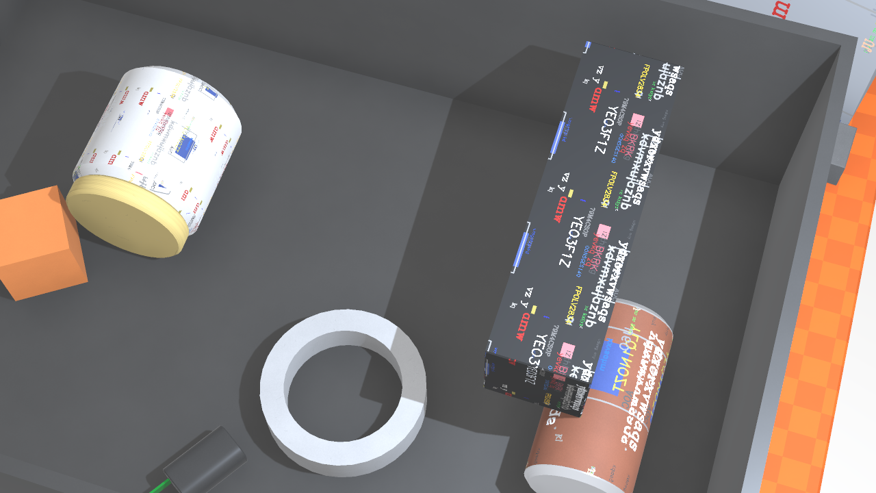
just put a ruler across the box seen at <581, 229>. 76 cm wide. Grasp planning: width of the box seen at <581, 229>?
Roughly 6 cm. The 76 cm figure must have the wrong number or unit.
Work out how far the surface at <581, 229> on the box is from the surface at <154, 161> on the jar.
28.4 cm
